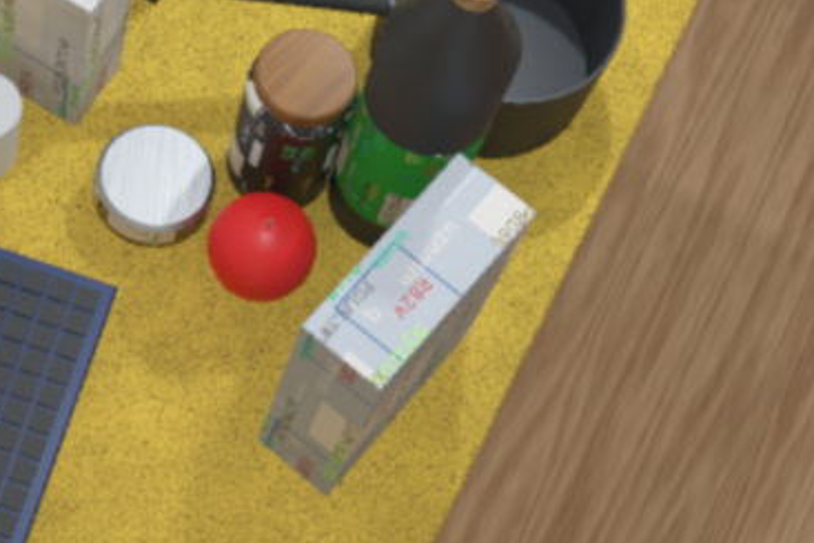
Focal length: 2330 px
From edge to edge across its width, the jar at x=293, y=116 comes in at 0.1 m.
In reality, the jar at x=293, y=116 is 0.1 m wide.
